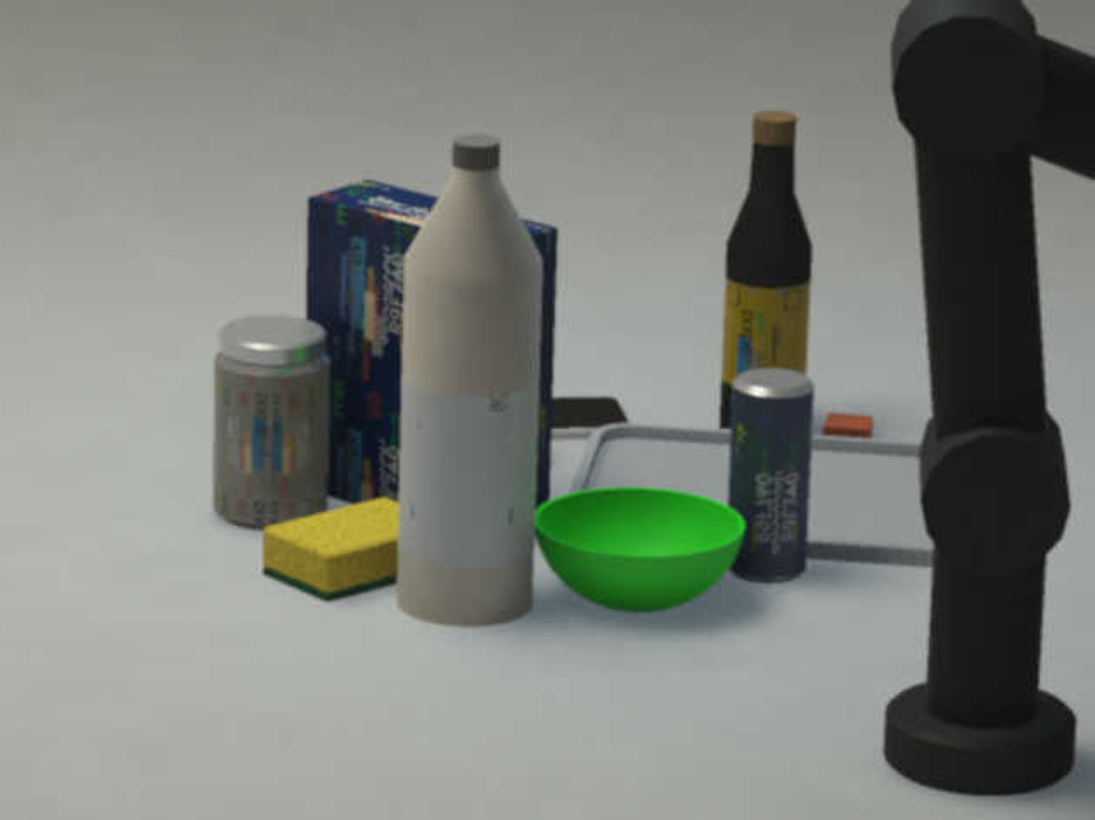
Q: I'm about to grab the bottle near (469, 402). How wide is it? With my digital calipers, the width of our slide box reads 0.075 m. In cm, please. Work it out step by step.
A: Distance ≈ 381.2 cm
Edge pixels: (402, 378), (539, 382)
Span in the image = √((539 - 402)² + (382 - 378)²) = 137 px
Focal length ≈ 5990 px
Real span = distance × span in the image / focal length = 381.2 × 137 / 5990 = 8.7 cm
